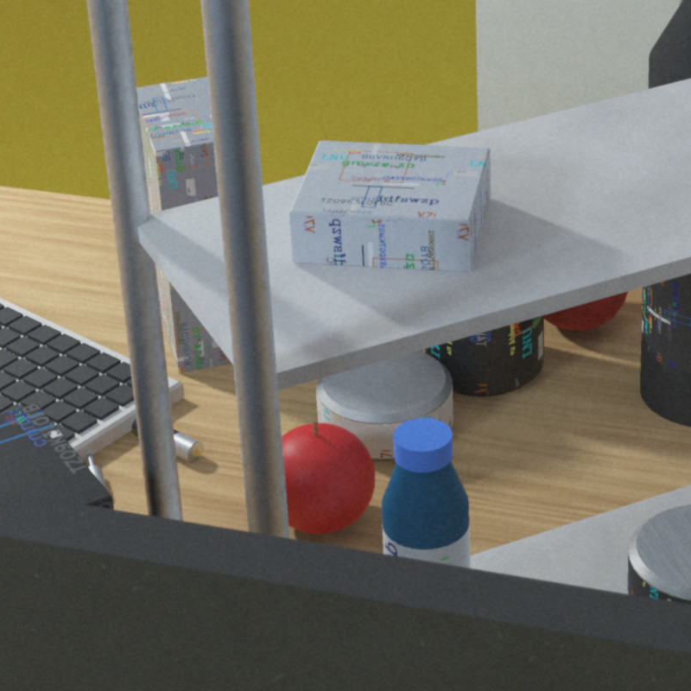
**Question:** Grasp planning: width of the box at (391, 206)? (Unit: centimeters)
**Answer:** 9 cm

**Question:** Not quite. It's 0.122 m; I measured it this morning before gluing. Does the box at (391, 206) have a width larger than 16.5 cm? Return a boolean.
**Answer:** false

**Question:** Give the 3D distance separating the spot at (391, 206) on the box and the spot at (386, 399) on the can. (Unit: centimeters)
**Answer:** 49.5 cm

